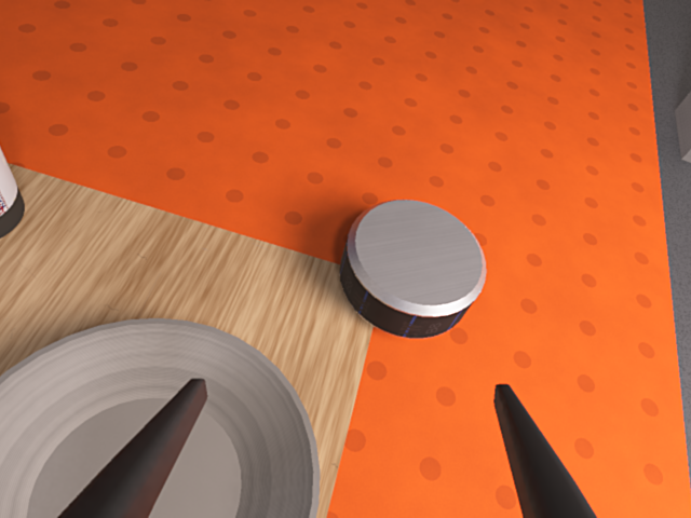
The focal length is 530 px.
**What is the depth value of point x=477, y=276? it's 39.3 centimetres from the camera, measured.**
39.3 centimetres

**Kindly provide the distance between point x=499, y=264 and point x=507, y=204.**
8 centimetres

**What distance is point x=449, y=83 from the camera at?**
62 centimetres

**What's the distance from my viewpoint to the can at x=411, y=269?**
38.6 centimetres

